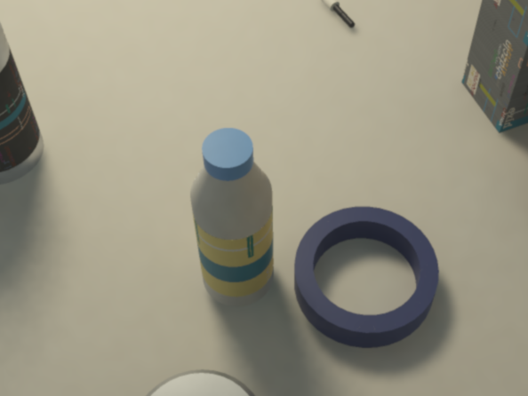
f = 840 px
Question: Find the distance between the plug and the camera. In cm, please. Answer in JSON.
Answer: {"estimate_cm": 77.7}

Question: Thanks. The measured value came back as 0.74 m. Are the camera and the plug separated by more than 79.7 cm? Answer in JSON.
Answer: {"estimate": false}

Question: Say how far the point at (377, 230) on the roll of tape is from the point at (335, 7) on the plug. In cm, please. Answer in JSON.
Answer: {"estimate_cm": 23.7}

